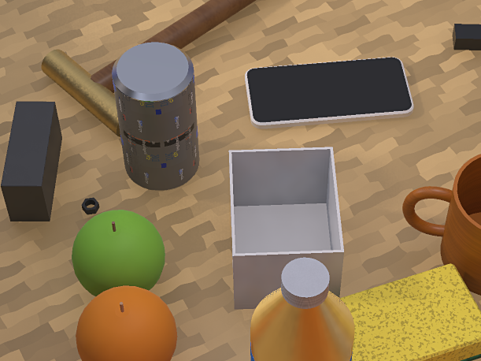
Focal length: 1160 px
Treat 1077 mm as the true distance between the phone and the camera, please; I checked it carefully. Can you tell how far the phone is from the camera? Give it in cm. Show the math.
Depth ≈ 107.7 cm (as stated)
There's nothing to calculate: the depth is 107.7 cm.
